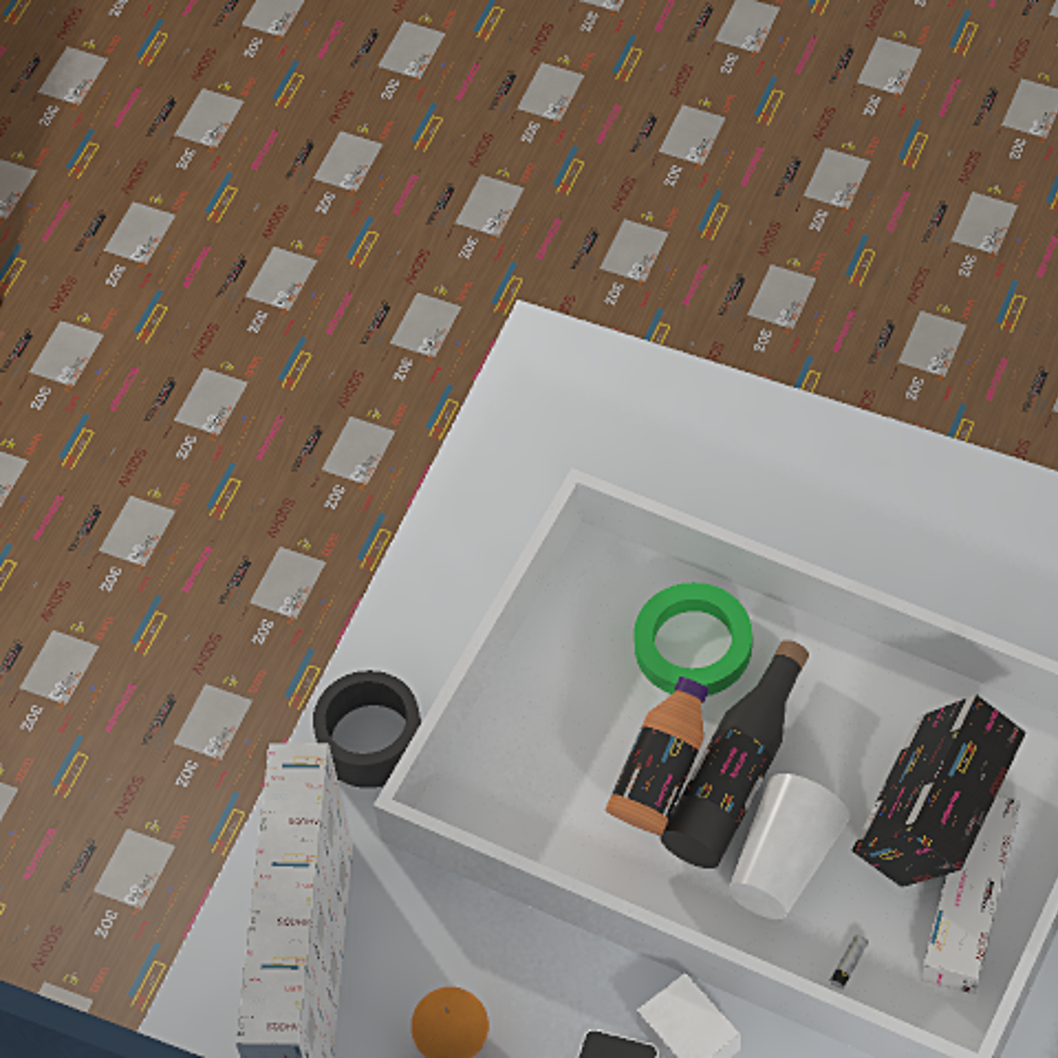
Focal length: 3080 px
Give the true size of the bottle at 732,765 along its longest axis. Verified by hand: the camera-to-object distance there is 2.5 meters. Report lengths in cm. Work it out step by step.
Depth ~ 250.0 cm, as given
Endpoints: (683, 860), (797, 643)
Apparent size = sqrt((797 - 683)**2 + (860 - 643)**2) = 245 px
Real size = depth * apparent size / focal length = 250.0 * 245 / 3080 = 19.9 cm
